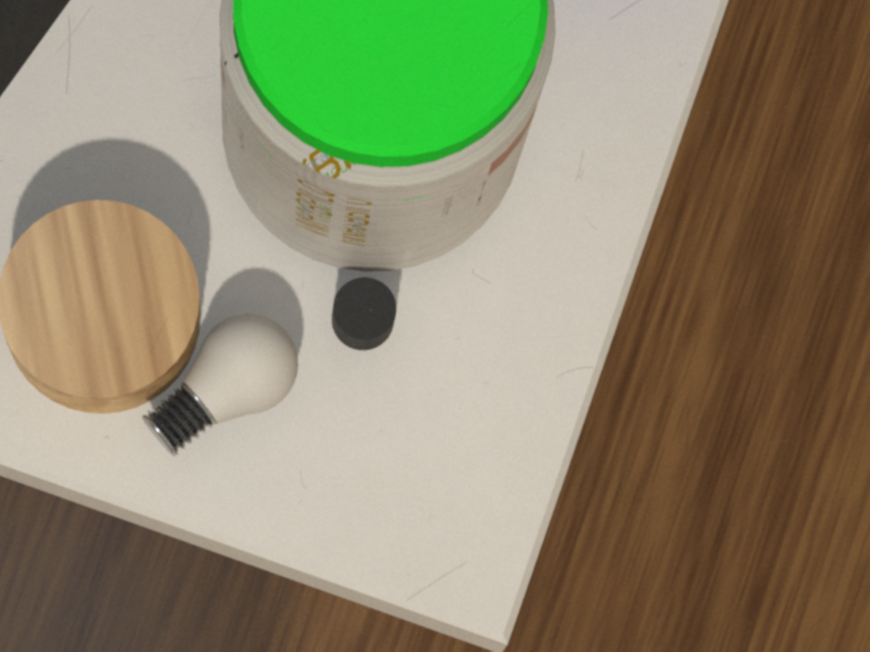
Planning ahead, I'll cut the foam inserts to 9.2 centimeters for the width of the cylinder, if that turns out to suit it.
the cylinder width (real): 5.1 centimeters
